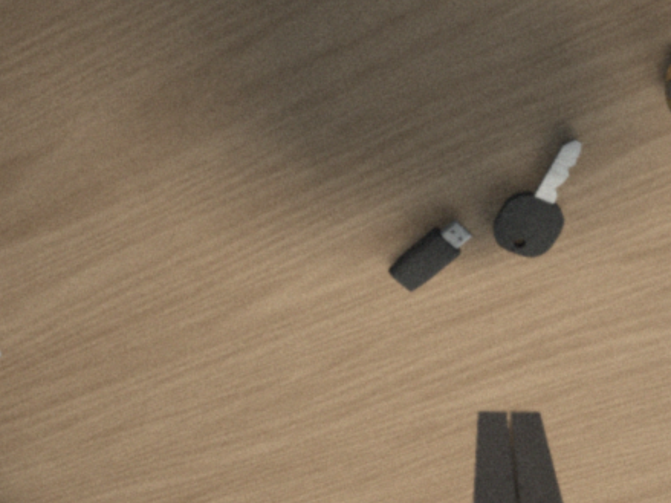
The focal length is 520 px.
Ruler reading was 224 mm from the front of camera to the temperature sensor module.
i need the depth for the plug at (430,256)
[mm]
166 mm

